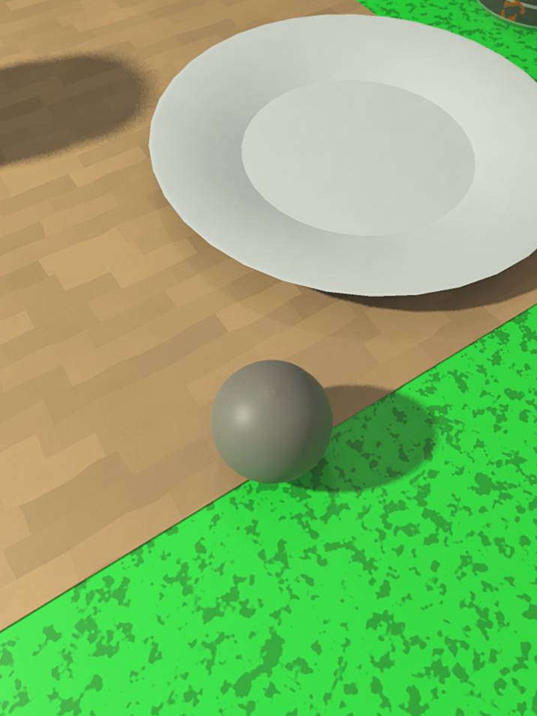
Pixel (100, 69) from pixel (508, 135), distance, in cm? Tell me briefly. Somewhere around 23.6 cm.
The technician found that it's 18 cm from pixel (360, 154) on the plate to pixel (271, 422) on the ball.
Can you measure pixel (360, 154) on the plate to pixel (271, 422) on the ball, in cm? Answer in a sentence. It's 18 cm.
